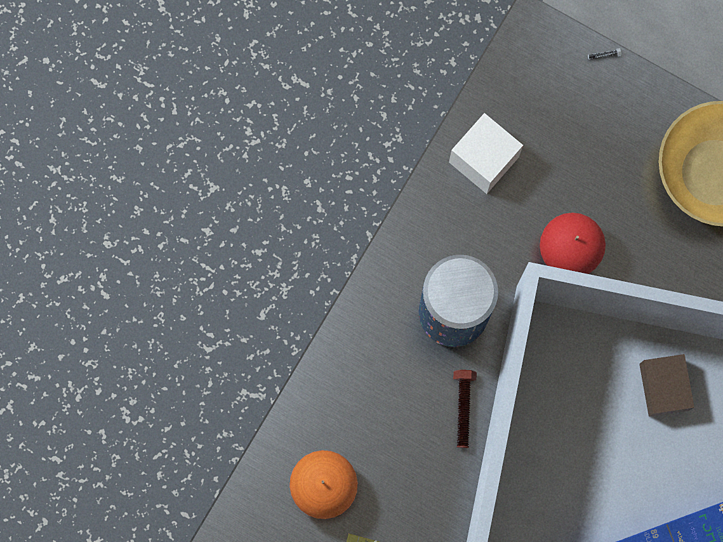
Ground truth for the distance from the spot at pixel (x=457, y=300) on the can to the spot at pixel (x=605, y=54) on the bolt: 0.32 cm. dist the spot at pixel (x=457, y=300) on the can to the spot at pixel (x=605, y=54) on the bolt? I think there's been a mix-up: it looks like 0.32 metres, not 0.32 cm.
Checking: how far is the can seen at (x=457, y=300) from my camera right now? About 1.55 metres.
